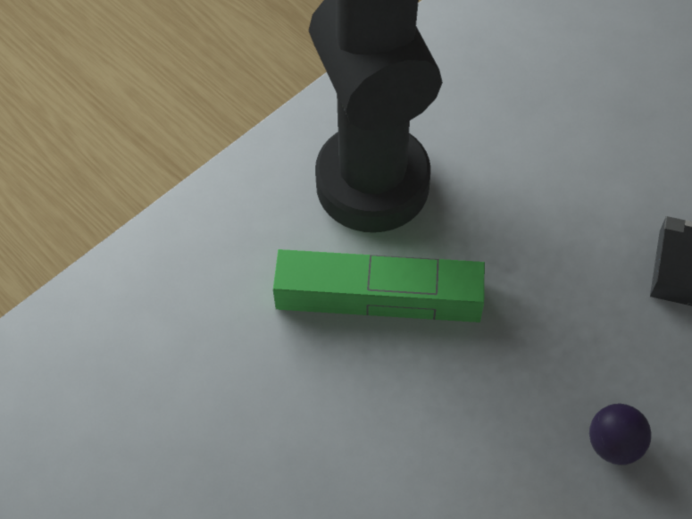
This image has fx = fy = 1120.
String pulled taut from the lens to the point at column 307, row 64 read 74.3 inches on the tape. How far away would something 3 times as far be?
222.9 inches
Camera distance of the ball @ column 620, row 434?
34.2 inches
